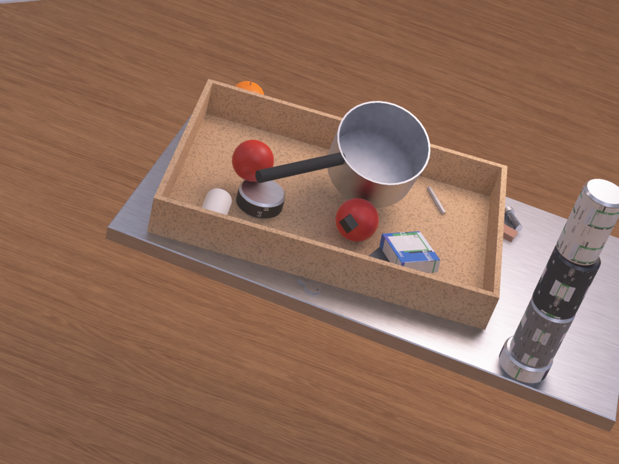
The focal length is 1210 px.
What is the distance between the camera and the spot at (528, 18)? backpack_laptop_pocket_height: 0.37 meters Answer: The camera is 4.53 meters from the spot at (528, 18).
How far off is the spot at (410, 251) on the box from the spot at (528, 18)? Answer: Around 2.67 meters.
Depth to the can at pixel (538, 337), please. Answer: Roughly 1.92 meters.
